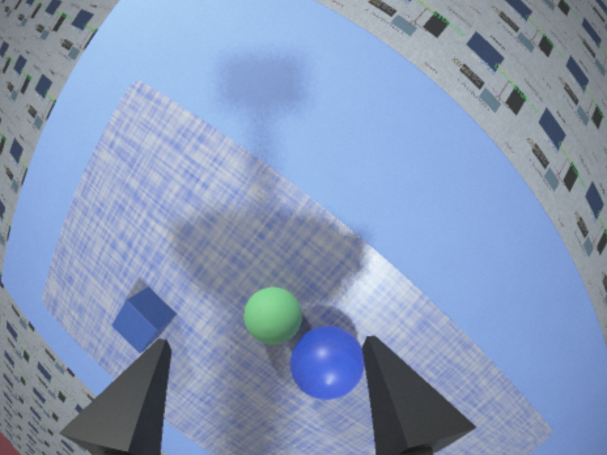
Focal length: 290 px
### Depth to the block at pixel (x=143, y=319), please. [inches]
Looks like 7.8 inches.

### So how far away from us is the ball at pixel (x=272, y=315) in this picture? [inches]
Roughly 7.3 inches.

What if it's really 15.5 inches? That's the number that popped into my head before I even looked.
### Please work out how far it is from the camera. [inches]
Looks like 7.3 inches.

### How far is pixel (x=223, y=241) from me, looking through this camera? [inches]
8.8 inches, roughly.

